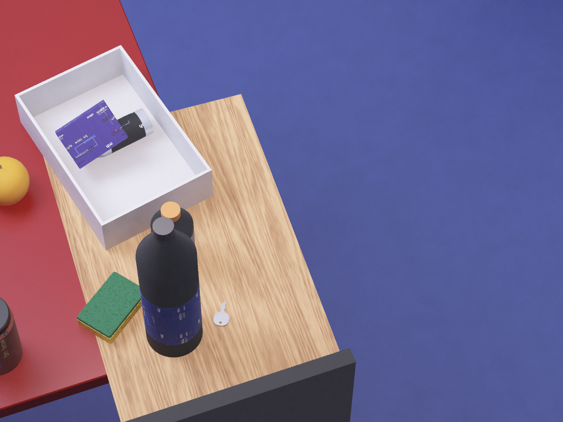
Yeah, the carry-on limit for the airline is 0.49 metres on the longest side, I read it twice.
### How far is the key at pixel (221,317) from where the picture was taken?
2.46 metres

